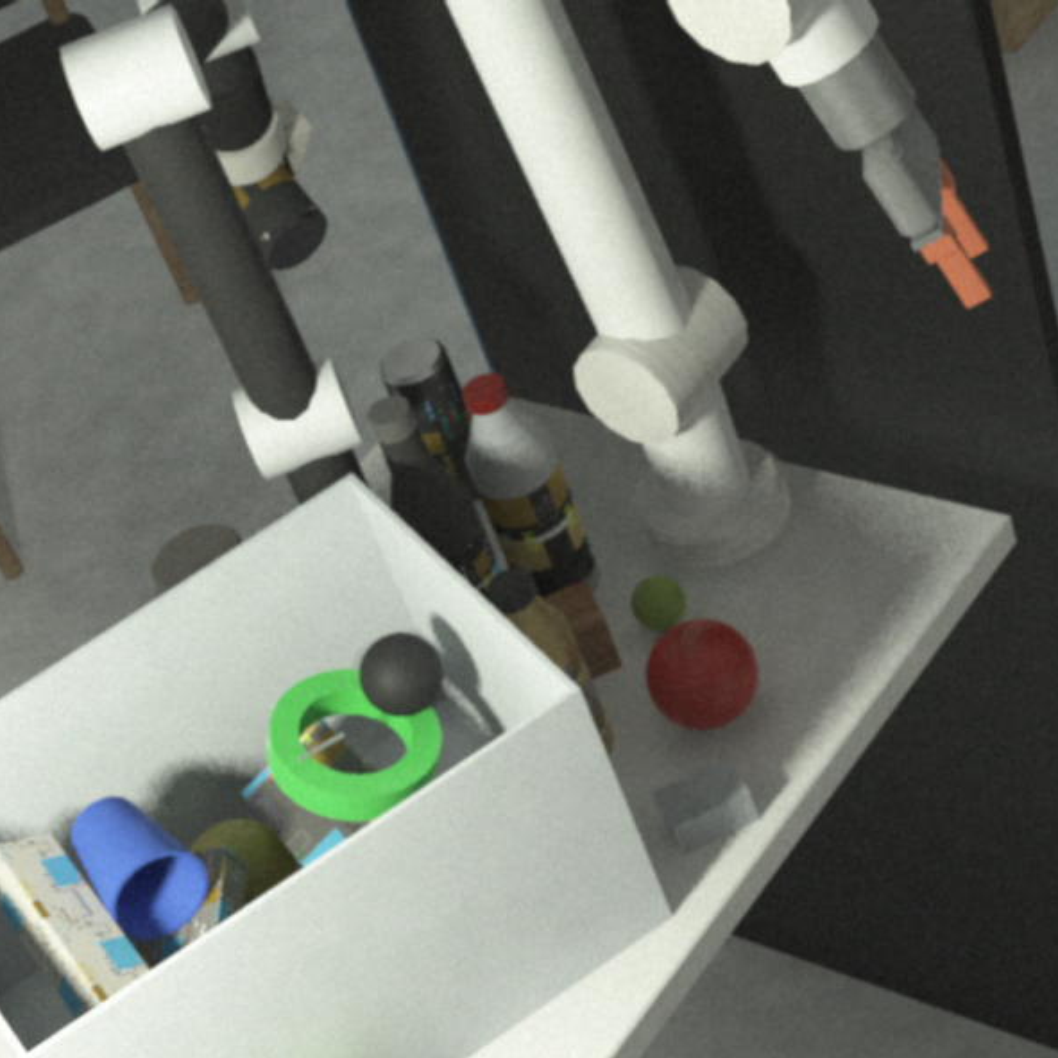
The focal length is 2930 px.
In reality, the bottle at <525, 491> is 0.06 m wide.
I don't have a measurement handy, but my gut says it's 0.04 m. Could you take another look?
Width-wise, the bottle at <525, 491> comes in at 0.06 m.
